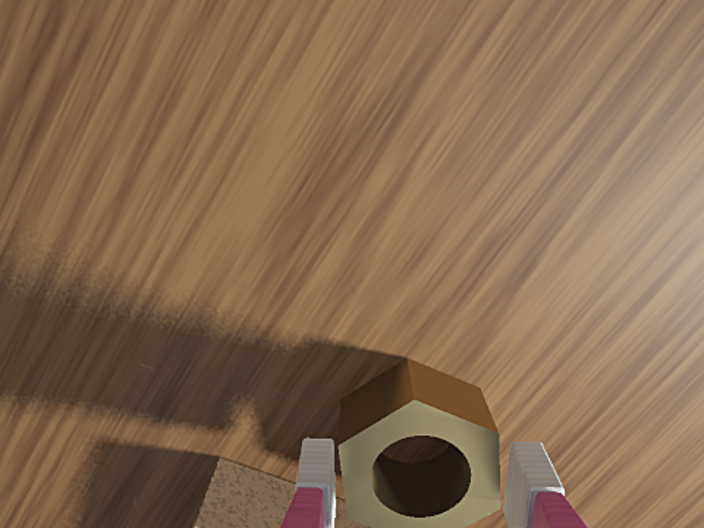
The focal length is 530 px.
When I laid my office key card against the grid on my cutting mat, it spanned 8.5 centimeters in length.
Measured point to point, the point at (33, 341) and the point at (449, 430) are 11.3 centimeters apart.
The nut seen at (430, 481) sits 14.5 centimeters from the camera.
